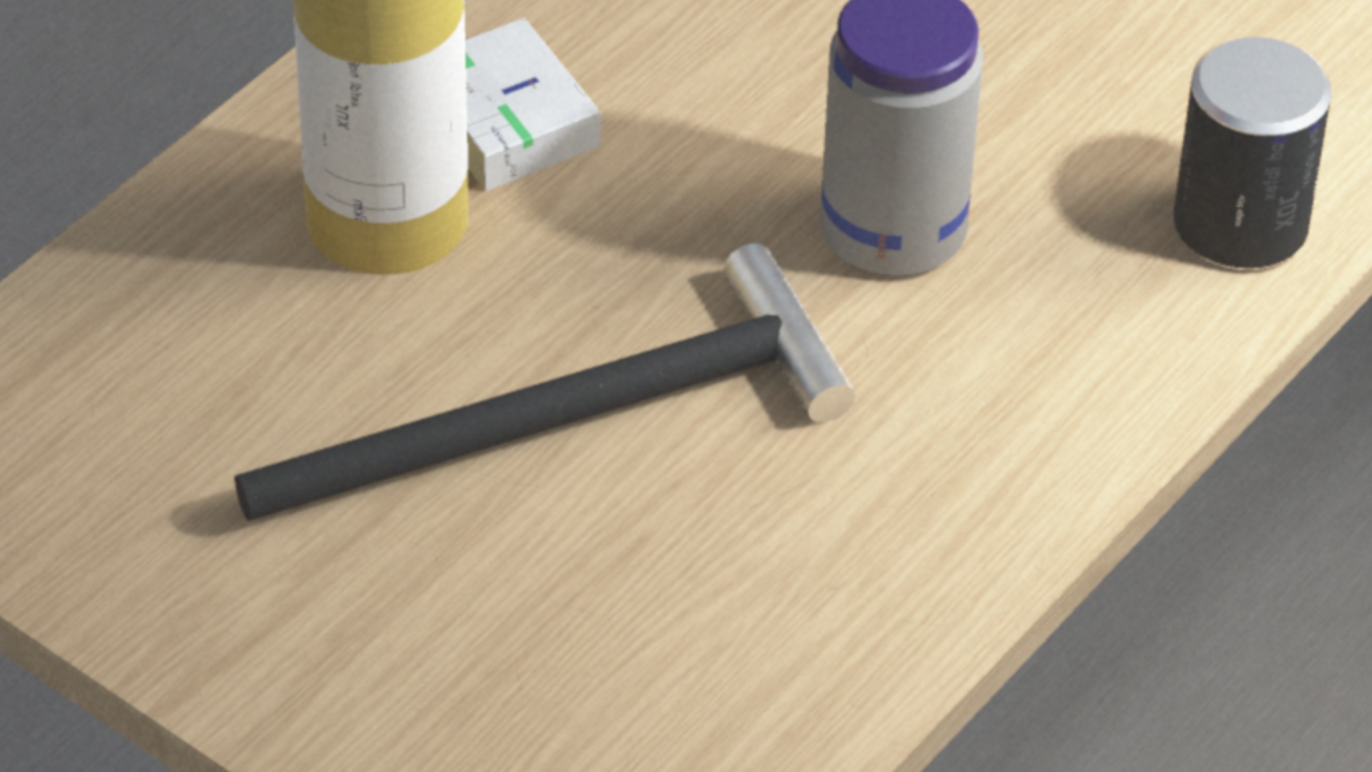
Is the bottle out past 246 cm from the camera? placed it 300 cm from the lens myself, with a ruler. Yes.
